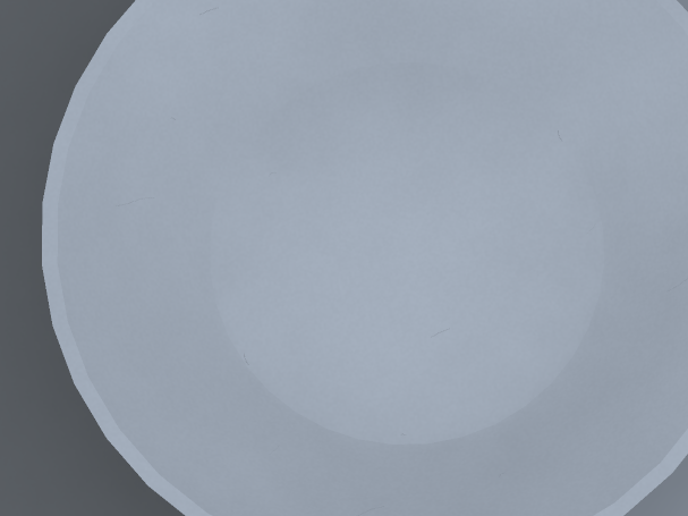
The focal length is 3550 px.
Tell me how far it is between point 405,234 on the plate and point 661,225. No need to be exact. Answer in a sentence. From point 405,234 on the plate to point 661,225 it is 5cm.
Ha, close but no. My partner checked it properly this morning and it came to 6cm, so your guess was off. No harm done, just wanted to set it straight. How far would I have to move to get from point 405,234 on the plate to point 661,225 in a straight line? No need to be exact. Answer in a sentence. The vector from point 405,234 on the plate to point 661,225 has a length of 6cm.
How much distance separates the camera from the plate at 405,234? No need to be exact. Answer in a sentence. In camera coordinates, the plate at 405,234 has a depth of 83cm.
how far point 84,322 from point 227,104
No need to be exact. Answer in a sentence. In the real scene, point 84,322 and point 227,104 are separated by 7cm, point to point.
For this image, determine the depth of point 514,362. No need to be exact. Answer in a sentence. The scene depth at point 514,362 is 82cm.
